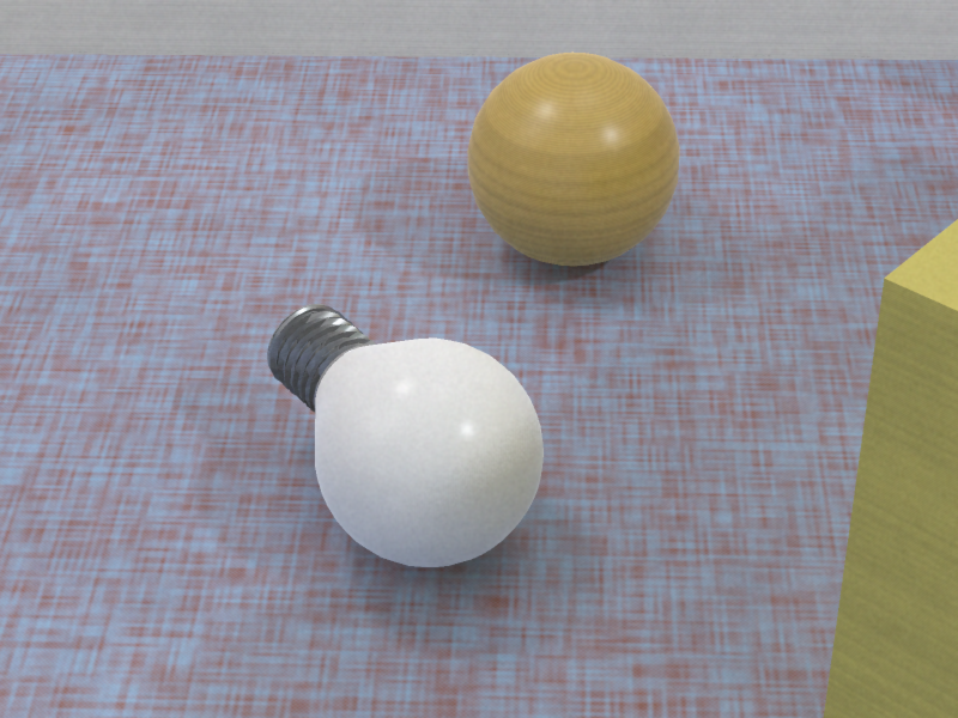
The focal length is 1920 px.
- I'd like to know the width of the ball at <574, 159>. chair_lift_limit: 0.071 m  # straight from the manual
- 0.065 m.
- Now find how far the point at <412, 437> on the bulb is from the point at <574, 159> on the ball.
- 0.135 m.
